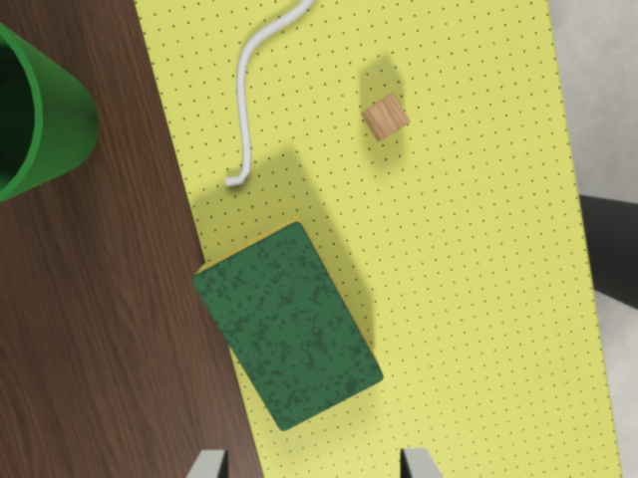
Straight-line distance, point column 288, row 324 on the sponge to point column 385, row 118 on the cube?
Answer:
125 mm
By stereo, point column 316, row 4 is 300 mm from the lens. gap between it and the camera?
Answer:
300 mm
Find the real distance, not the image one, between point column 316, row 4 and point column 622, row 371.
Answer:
980 mm
